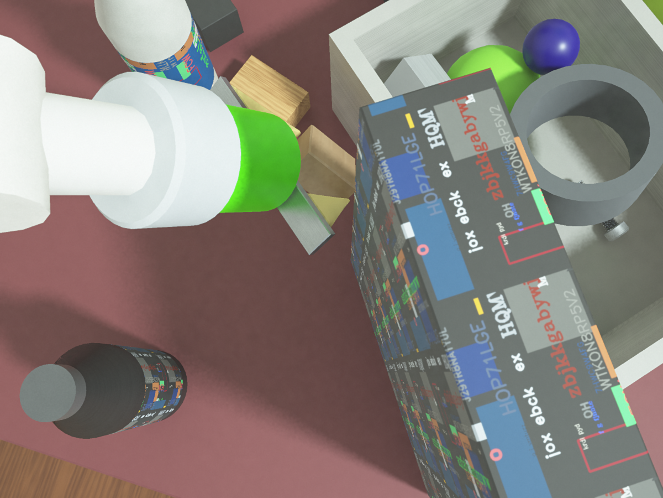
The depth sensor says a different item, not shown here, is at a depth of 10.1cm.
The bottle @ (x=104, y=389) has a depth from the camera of 34.1cm.
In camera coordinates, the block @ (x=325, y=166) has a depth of 39.3cm.
